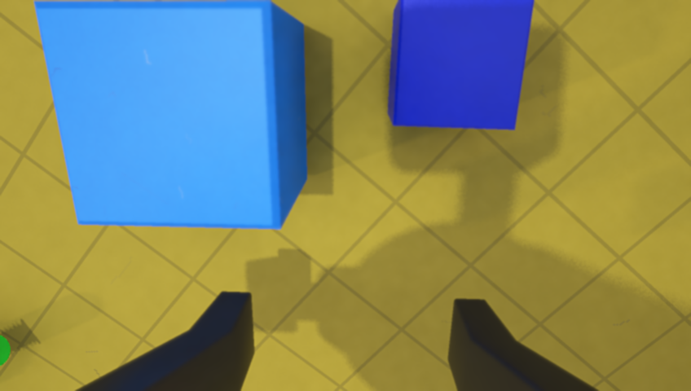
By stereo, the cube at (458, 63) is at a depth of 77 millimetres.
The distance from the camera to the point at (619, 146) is 103 millimetres.
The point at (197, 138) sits 69 millimetres from the camera.
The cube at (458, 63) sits 77 millimetres from the camera.
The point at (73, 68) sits 67 millimetres from the camera.
